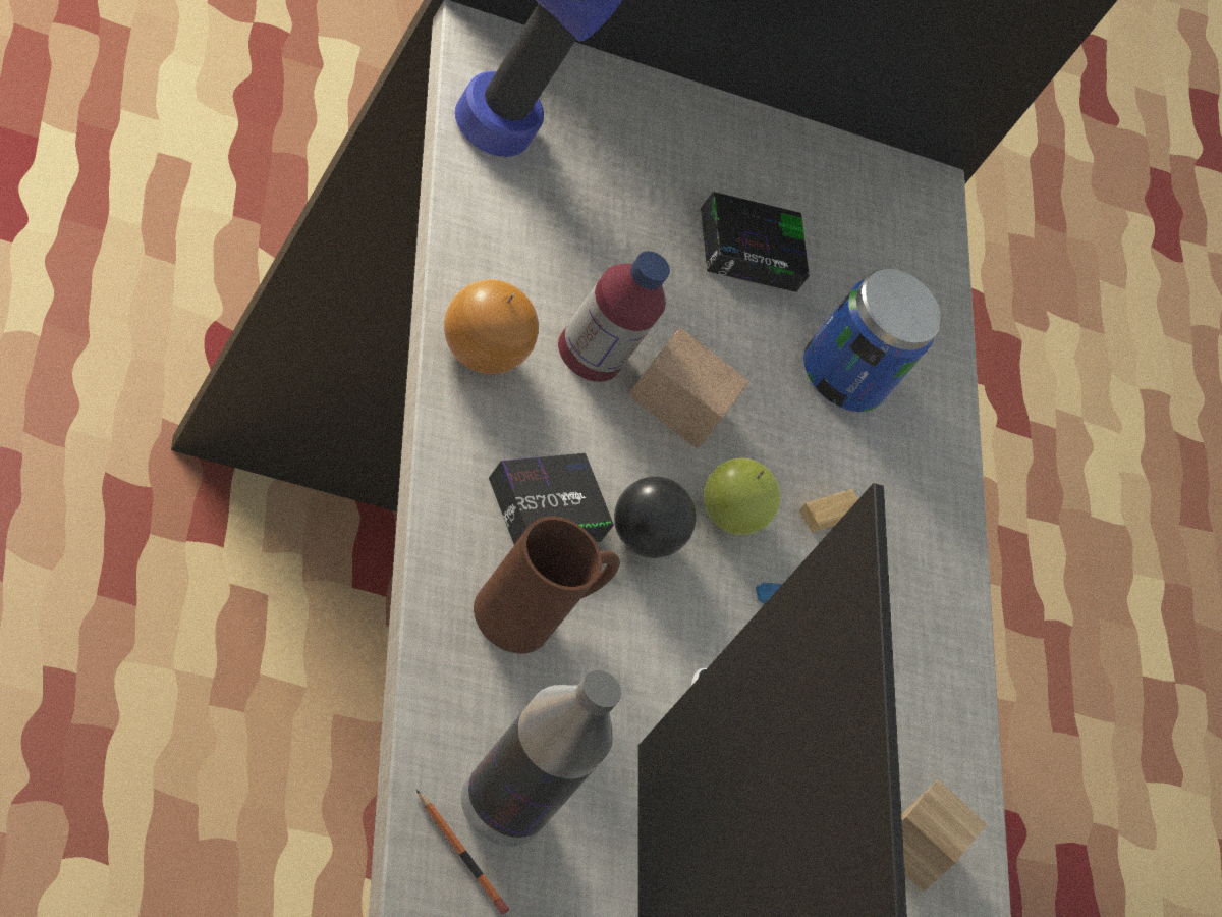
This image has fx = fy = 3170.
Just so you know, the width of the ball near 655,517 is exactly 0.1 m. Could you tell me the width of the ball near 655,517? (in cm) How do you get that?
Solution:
Real span ≈ 10.0 cm (given)
No estimate is needed, so the answer is 10.0 cm.
